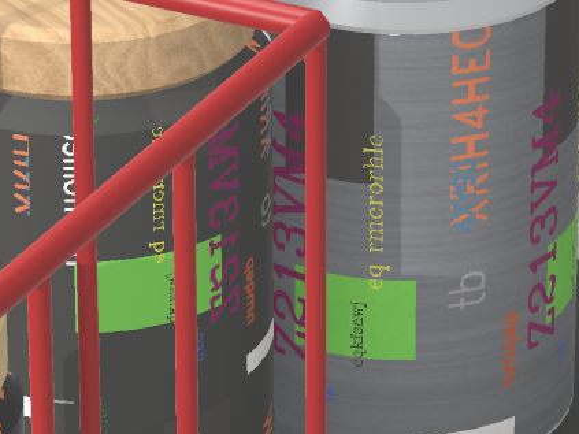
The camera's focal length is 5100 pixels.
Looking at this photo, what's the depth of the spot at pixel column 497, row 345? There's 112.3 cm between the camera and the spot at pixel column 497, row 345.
112.3 cm
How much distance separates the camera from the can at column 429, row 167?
109.6 cm
